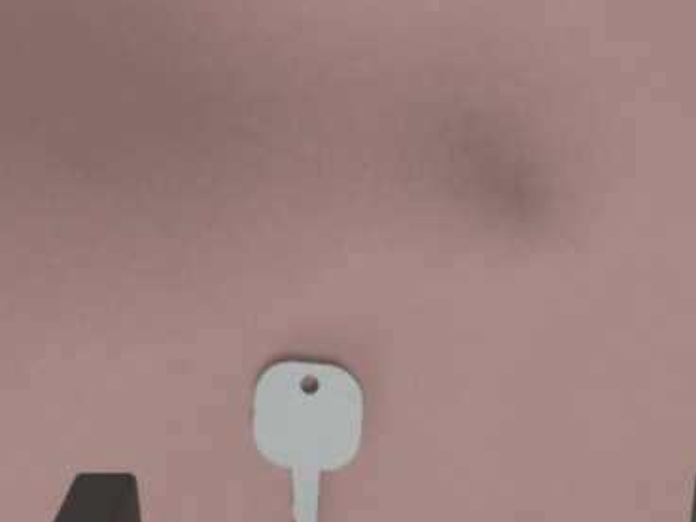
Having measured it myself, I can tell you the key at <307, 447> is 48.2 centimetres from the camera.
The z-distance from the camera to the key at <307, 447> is 48.2 centimetres.
